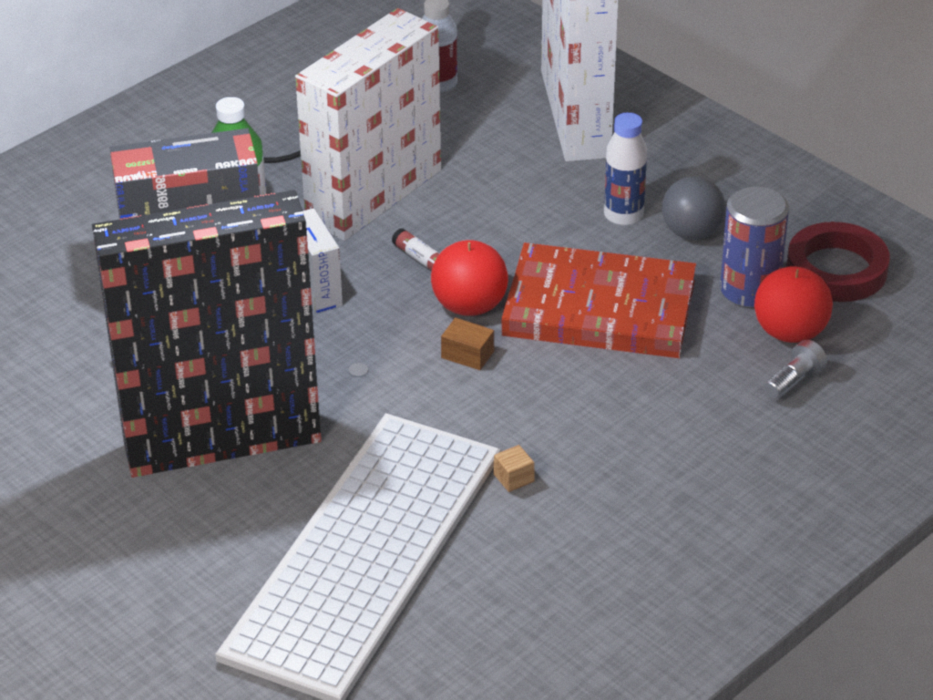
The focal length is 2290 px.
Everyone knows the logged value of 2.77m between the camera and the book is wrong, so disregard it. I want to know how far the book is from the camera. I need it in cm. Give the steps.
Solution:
Physical size ≈ 19.5 cm
Edges: (510, 288), (688, 311)
Apparent size = √((688 − 510)² + (311 − 288)²) = 179 px
Depth = focal length × physical size ÷ apparent size = 2290 × 19.5 ÷ 179 = 249.5 cm
